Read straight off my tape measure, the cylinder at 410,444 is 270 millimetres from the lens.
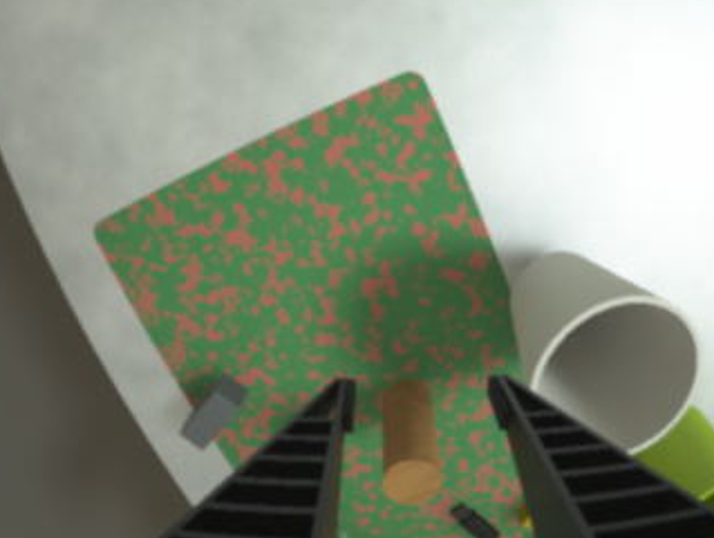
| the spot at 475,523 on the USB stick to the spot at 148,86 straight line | 344 millimetres |
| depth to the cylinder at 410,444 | 270 millimetres |
